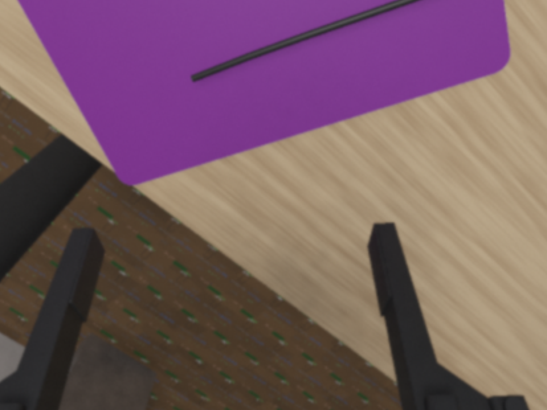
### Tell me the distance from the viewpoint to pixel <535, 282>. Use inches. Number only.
14.9

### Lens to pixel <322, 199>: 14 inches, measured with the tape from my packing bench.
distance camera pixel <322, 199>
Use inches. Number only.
14

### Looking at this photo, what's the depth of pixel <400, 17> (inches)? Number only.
11

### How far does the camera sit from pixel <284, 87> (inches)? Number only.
12.1

